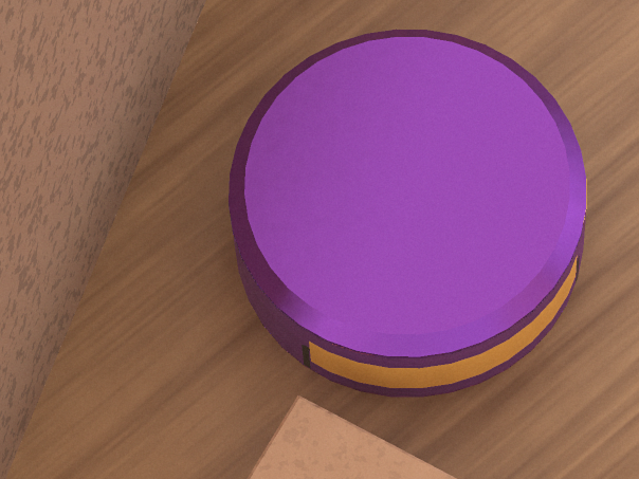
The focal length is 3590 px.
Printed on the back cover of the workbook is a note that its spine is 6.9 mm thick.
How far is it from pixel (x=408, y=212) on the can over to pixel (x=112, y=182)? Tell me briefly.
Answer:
approx 76 mm
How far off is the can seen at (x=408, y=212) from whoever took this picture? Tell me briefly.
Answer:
Somewhere near 844 mm.
